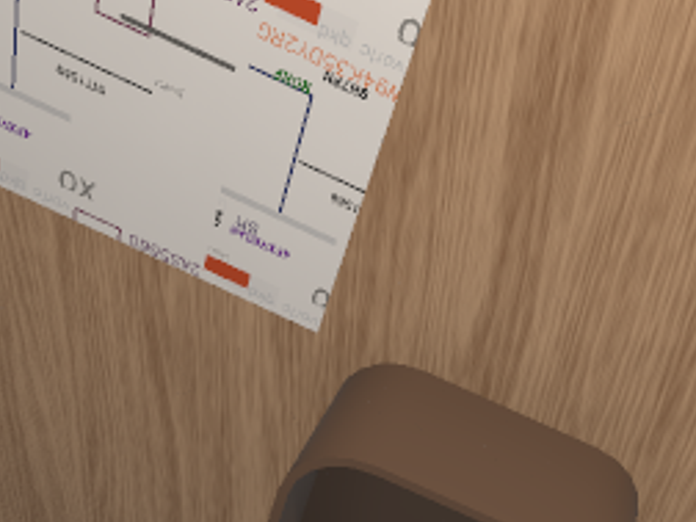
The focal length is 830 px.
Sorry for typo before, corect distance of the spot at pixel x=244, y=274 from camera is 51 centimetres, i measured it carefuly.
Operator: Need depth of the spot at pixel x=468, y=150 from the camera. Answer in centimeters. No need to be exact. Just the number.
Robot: 43
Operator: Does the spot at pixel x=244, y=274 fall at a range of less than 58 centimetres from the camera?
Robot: Yes
